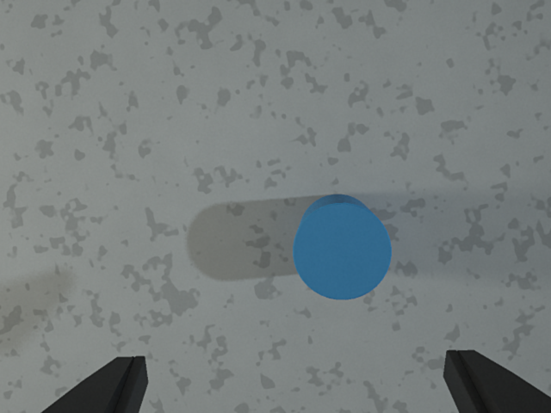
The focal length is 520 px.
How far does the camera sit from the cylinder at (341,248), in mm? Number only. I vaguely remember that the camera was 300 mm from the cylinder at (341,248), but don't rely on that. 225
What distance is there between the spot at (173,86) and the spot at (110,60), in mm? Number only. 38
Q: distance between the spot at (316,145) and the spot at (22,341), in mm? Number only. 207
